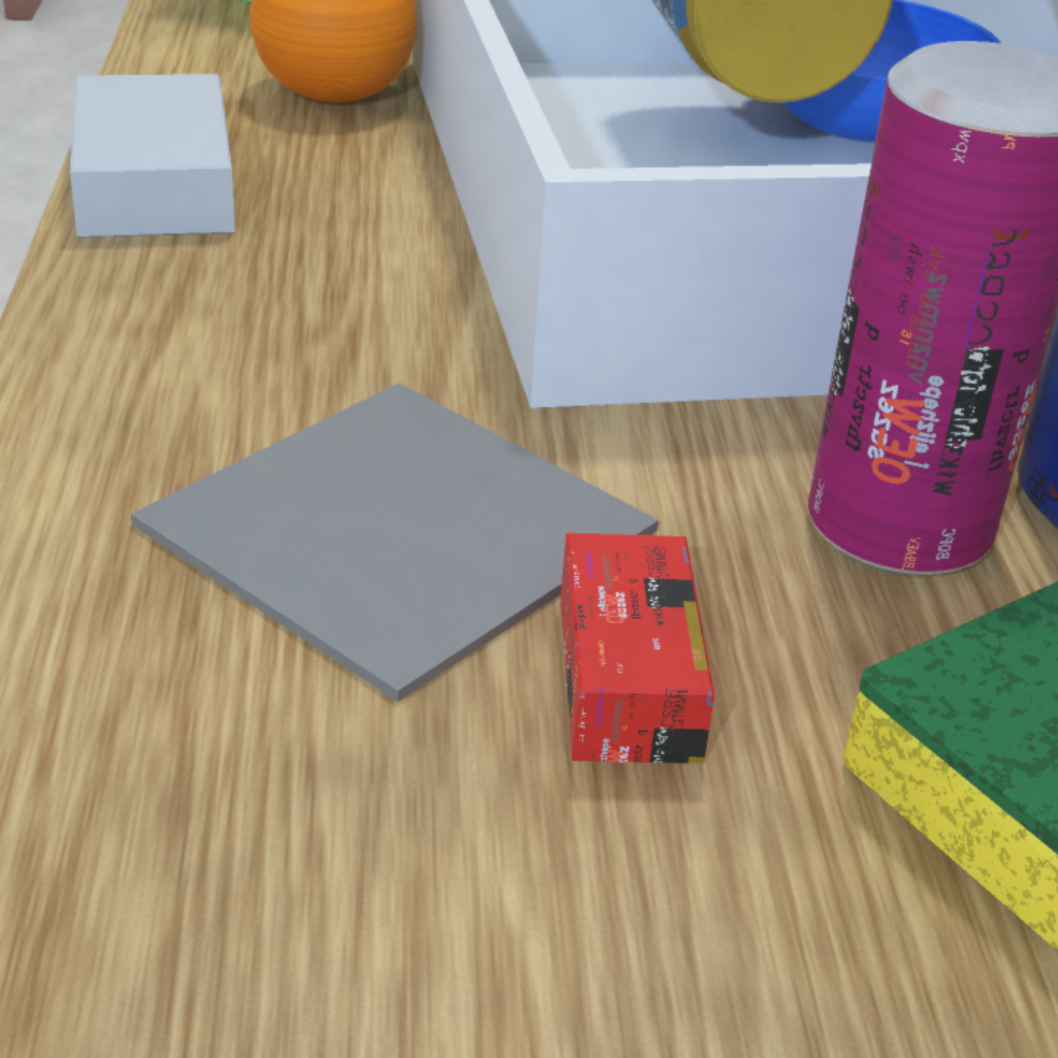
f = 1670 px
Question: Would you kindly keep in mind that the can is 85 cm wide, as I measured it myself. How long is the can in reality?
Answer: 13.9 cm.

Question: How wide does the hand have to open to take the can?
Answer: About 5.1 cm, going by the photo. Is 85 cm a typo?

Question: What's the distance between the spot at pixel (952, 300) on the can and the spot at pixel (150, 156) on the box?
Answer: 31.2 cm.

